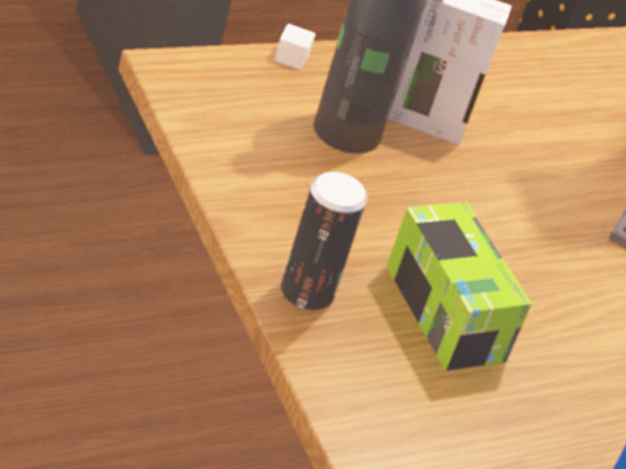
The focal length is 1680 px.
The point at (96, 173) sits 3.07 meters from the camera.
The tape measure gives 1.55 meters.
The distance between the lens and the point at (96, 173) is 1.55 meters.
